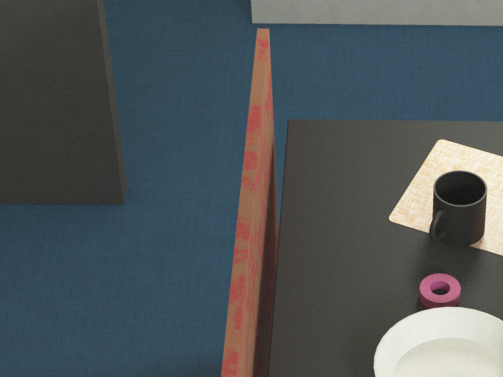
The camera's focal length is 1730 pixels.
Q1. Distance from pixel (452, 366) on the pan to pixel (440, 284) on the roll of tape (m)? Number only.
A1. 0.17

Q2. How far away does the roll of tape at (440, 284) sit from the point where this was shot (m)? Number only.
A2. 2.77

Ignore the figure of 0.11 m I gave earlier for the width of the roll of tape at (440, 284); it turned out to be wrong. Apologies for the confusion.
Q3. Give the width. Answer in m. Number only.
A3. 0.06

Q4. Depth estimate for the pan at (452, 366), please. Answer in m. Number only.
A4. 2.65

